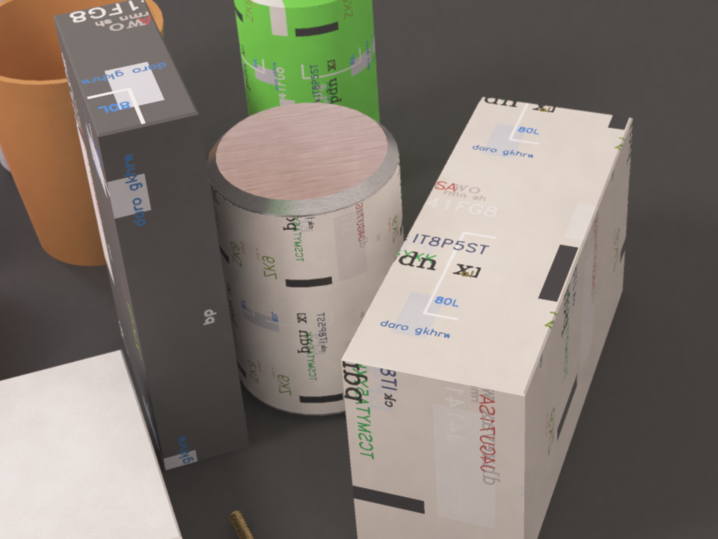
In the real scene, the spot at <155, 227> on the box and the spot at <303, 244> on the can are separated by 0.059 meters, point to point.
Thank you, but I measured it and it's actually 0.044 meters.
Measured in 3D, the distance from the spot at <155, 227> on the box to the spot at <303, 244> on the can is 0.044 meters.
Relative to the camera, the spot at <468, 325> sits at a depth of 0.39 meters.
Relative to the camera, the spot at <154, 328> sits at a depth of 0.419 meters.
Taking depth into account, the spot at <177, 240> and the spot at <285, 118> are 0.063 meters apart.
